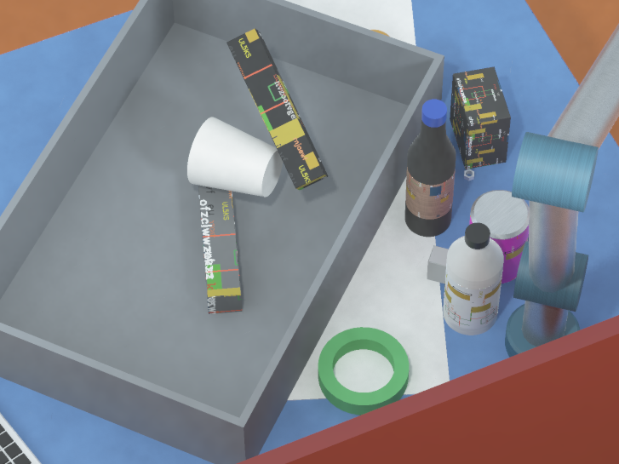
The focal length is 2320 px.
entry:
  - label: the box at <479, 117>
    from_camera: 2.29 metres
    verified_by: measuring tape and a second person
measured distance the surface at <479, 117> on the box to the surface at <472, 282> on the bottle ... 0.21 metres
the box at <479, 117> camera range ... 2.29 metres
